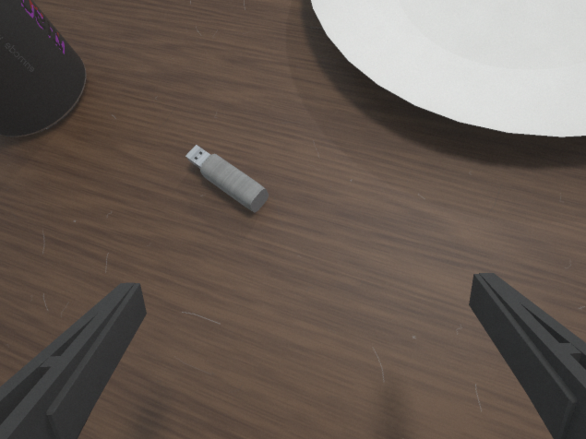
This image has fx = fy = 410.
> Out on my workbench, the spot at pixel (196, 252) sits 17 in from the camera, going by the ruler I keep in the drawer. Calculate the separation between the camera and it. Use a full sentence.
The distance from the camera to the spot at pixel (196, 252) is 17 in.
